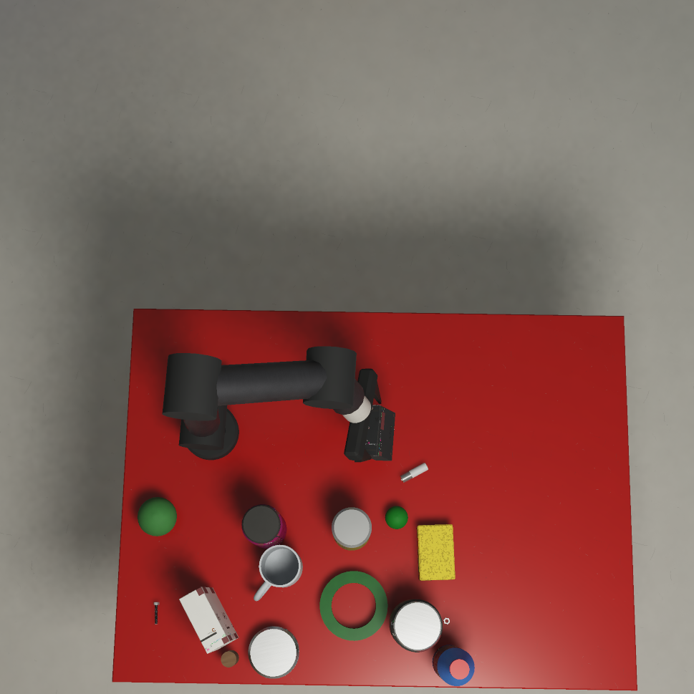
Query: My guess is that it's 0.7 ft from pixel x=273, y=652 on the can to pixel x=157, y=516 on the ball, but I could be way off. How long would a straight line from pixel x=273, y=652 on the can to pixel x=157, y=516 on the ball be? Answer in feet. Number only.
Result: 1
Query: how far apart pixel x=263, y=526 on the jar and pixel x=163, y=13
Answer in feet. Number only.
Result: 5.6
